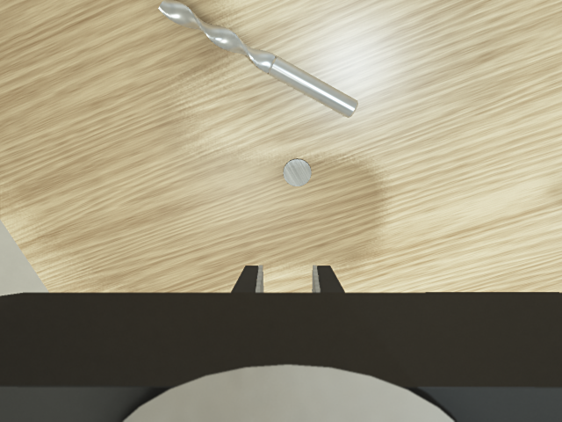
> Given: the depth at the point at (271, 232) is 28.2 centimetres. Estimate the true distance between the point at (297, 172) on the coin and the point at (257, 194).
3.2 centimetres
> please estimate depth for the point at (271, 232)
28.2 centimetres
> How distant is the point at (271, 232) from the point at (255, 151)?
6 centimetres
